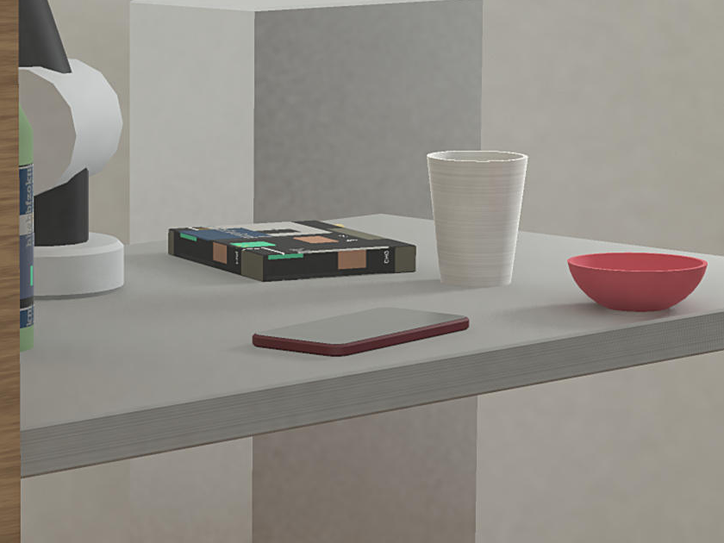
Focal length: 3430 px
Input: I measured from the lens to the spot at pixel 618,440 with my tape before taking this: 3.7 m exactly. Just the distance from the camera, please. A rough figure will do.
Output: 3.7 m
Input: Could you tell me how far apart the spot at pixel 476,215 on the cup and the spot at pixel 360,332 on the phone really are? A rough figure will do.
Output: 0.2 m
